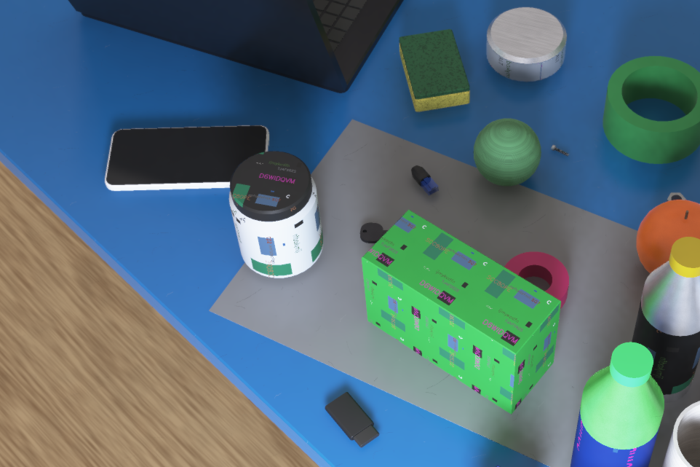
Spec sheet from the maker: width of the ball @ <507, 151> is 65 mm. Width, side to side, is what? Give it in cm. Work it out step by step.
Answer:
Actual size: about 6.5 cm (given)
Answer: 6.5 cm
